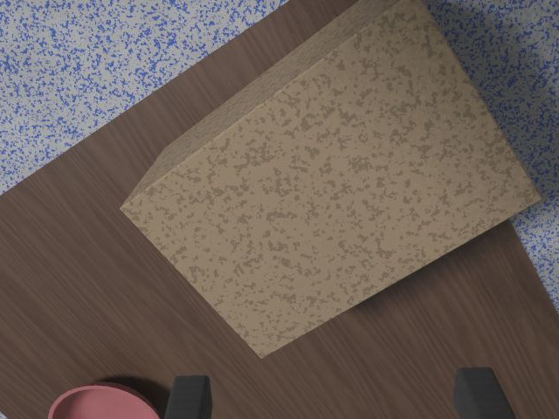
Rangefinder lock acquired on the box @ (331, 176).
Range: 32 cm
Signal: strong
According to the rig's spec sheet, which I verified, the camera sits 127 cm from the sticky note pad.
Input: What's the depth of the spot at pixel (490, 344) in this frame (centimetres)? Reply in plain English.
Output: The camera is 50.8 cm from the spot at pixel (490, 344).
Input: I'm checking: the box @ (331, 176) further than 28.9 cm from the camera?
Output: Yes.
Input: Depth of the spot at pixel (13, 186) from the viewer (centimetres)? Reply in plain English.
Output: Depth: 46.6 cm.
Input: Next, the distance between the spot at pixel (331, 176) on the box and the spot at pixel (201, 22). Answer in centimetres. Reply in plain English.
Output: I get 16.8 cm.
